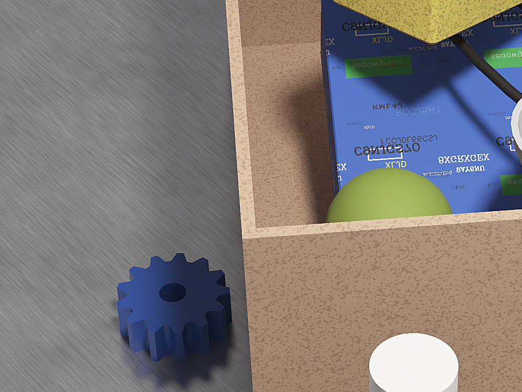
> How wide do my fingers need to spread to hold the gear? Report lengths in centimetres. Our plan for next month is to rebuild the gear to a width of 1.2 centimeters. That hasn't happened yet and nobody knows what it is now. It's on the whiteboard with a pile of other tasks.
5.6 centimeters
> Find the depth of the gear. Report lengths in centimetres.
98.8 centimeters
